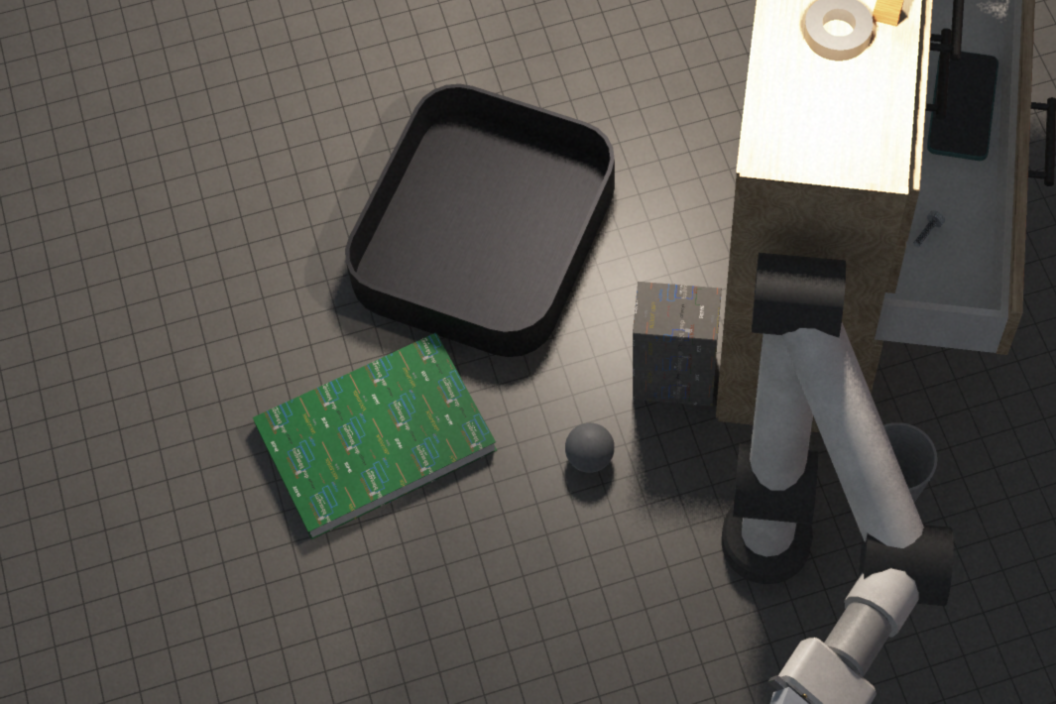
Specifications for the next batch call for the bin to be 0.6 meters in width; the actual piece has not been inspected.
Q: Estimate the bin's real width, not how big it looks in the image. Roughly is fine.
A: 0.3 meters
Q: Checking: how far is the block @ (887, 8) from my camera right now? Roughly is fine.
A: 2 meters
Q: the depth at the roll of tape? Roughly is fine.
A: 1.9 meters
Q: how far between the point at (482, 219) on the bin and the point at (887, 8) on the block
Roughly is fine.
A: 0.7 meters
